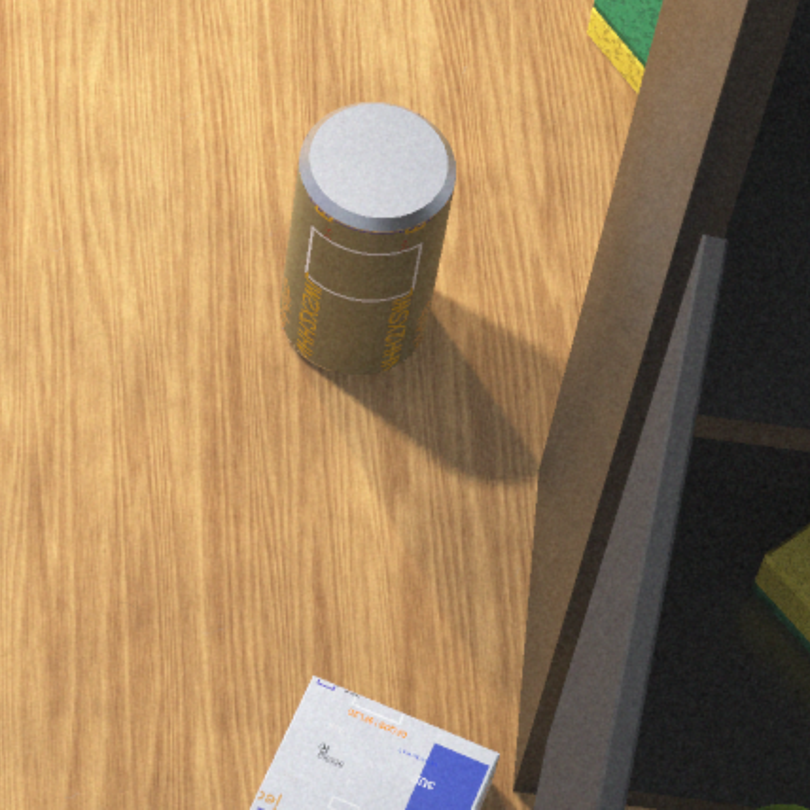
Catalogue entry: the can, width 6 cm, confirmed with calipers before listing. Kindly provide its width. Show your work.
True size: about 6.0 cm (from the question)
So the width is 6.0 cm.
